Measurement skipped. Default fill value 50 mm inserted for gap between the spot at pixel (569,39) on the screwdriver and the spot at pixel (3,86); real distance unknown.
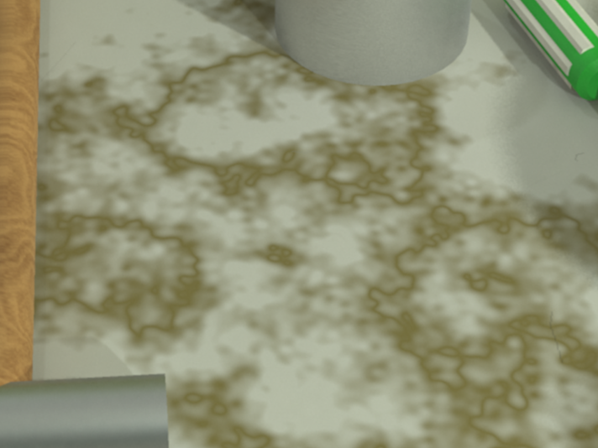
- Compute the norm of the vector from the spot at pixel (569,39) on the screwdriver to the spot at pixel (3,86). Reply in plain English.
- About 222 mm, straight-line.
